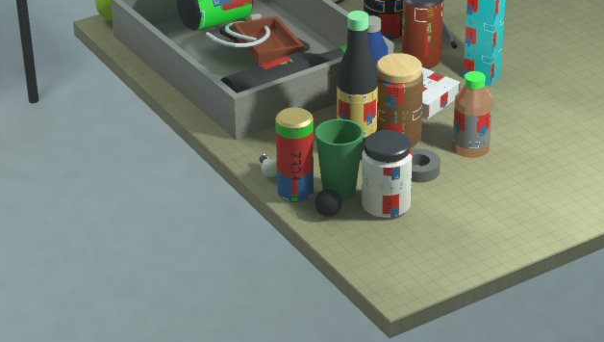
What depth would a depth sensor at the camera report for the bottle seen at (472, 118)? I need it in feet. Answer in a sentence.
The bottle seen at (472, 118) is at a depth of 7.7 feet.
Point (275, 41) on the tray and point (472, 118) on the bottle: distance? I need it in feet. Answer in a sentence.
Taking depth into account, point (275, 41) on the tray and point (472, 118) on the bottle are 1.3 feet apart.
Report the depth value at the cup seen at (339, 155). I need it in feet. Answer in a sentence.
Measured from the camera, the cup seen at (339, 155) is 7.4 feet away.
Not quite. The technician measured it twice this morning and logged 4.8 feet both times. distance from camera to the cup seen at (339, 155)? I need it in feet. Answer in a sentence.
Along the camera's viewing axis, the cup seen at (339, 155) is 4.8 feet out.
